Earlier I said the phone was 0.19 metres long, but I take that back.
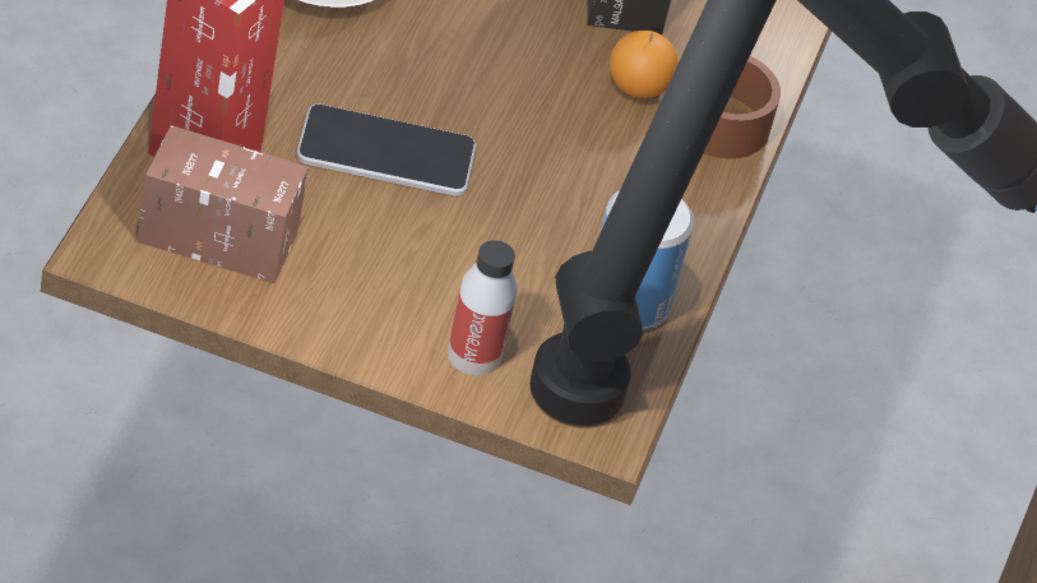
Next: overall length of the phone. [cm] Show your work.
Distance ≈ 312.4 cm
Endpoints: (302, 131), (470, 167)
Apparent size = √((470 - 302)² + (167 - 131)²) = 172 px
Focal length ≈ 3580 px
Physical size = distance × apparent size / focal length = 312.4 × 172 / 3580 = 15.0 cm
